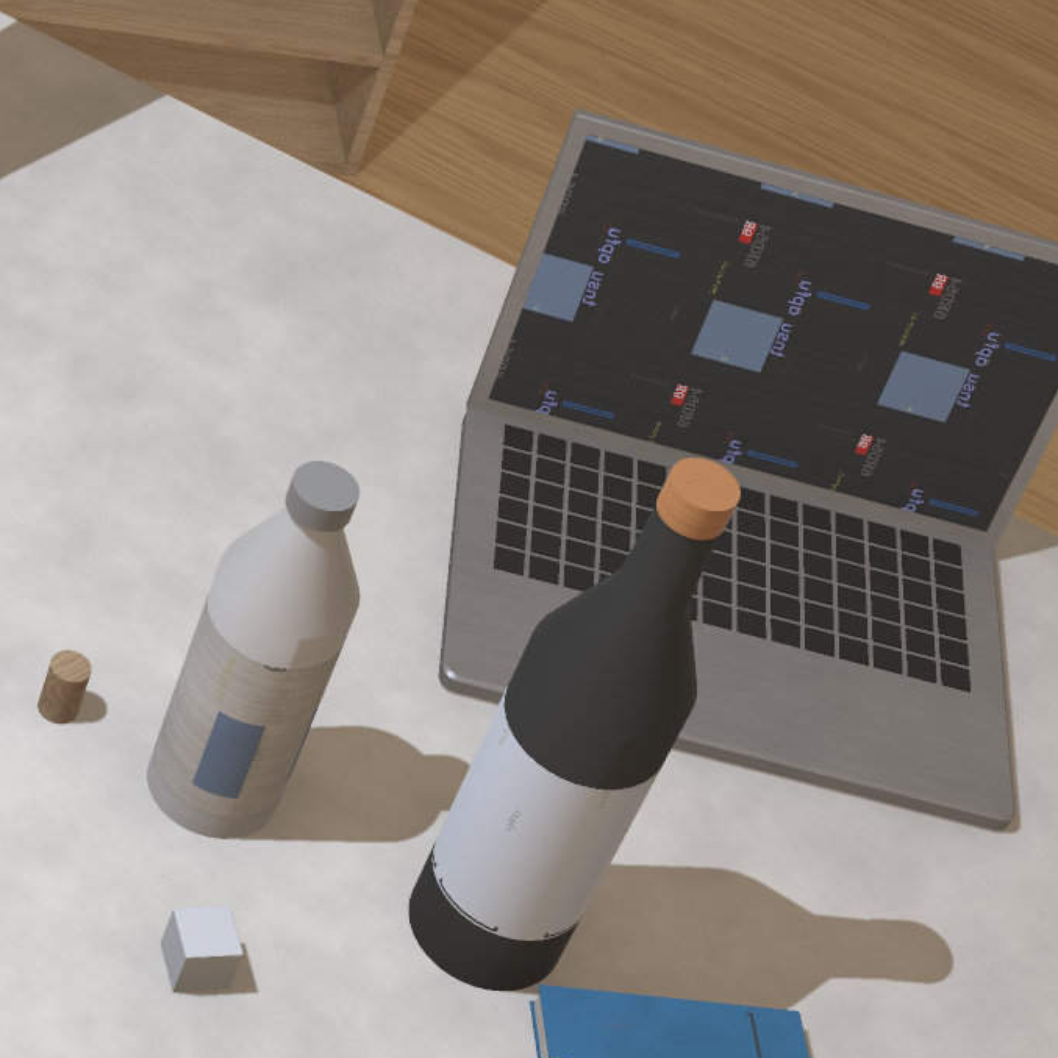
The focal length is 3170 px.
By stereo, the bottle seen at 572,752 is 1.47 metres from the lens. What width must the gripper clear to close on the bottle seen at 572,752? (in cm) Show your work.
Distance ≈ 147.0 cm, as given
Opposite edges: (510, 683), (664, 760)
Size in the image = sqrt((664 - 510)^2 + (760 - 683)^2) = 172 px
Physical size = distance * size in the image / focal length = 147.0 * 172 / 3170 = 8.0 cm
